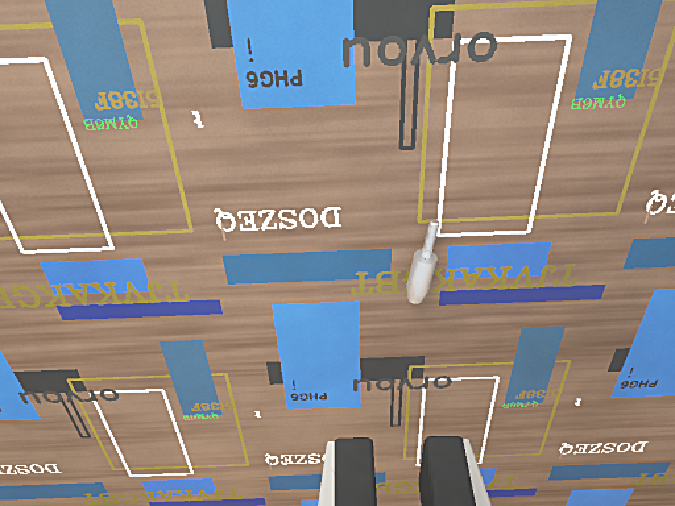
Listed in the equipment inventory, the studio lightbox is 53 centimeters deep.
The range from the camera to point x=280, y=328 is 27 centimeters.
